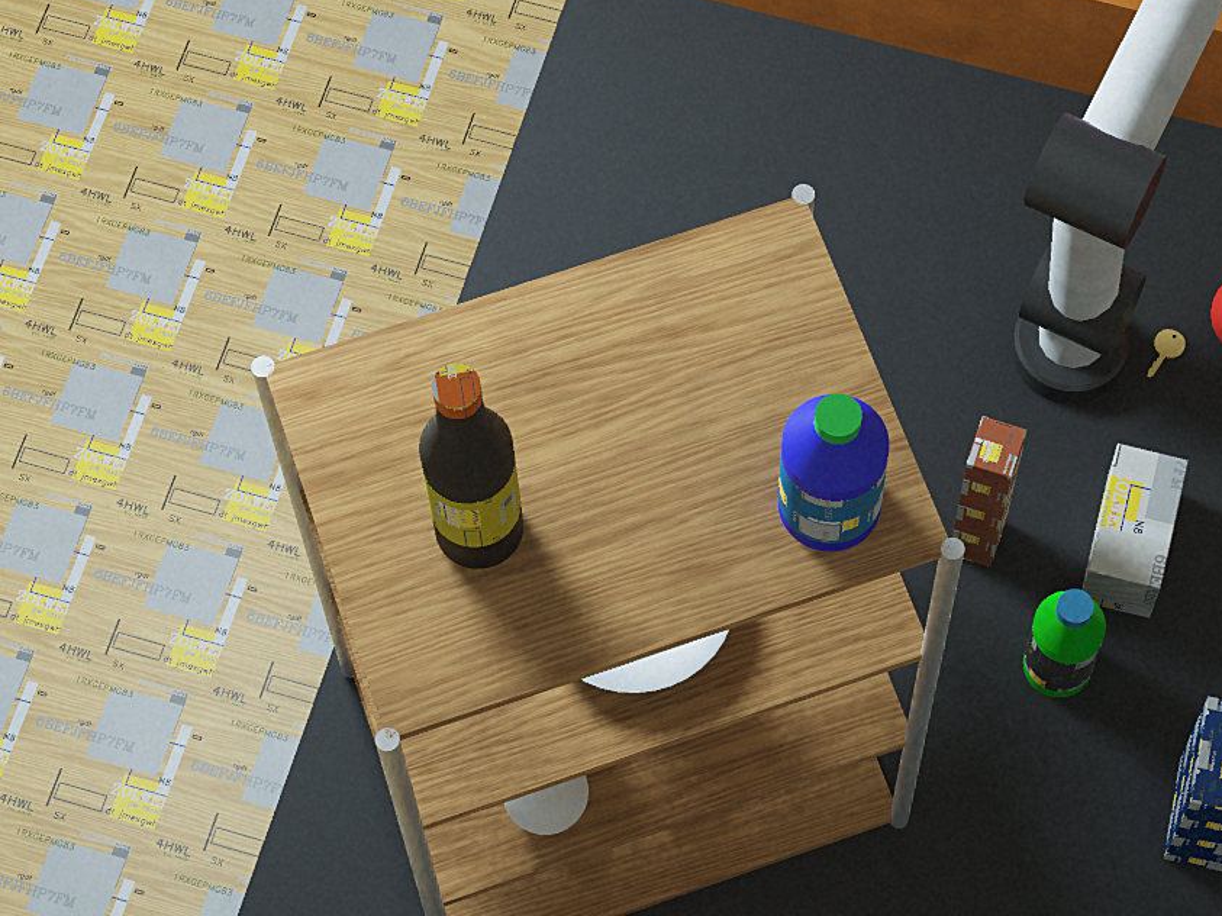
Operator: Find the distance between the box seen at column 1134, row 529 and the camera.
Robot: 9.1 feet.
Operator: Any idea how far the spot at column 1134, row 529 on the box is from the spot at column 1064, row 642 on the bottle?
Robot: 0.5 feet.
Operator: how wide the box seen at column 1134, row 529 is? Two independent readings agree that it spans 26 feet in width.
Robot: Roughly 0.2 feet. The 26 feet figure must have the wrong number or unit.
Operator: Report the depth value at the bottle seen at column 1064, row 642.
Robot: 8.8 feet.
